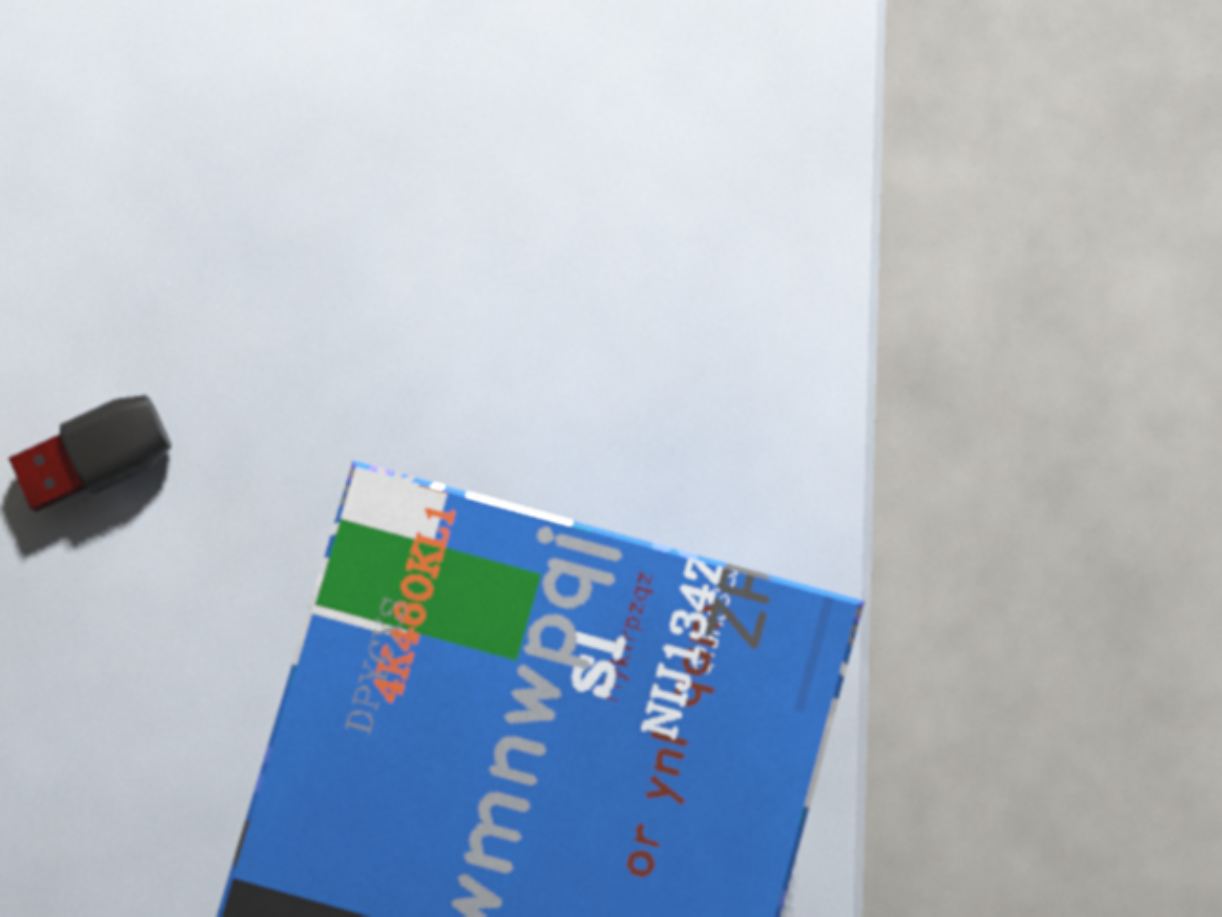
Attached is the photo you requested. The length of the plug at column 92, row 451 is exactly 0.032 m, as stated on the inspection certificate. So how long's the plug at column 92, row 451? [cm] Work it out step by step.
Actual size ≈ 3.2 cm (given)
No estimate is needed, so the answer is 3.2 cm.
